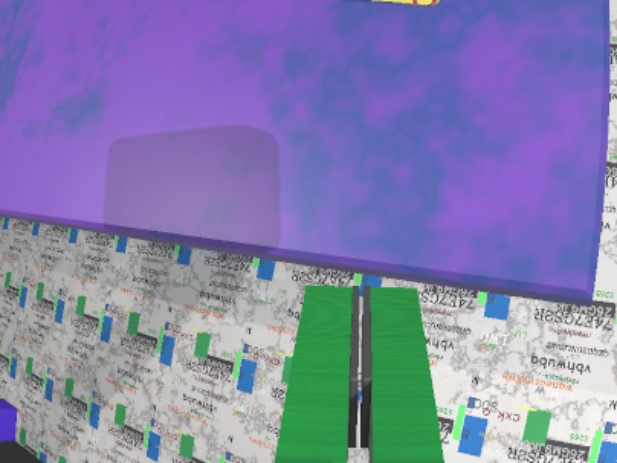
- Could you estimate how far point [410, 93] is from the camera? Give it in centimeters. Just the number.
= 14.6
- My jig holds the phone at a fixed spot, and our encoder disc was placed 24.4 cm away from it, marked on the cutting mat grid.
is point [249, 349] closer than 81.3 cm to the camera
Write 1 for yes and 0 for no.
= 0
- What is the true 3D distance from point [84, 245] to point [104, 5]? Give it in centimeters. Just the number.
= 142.1
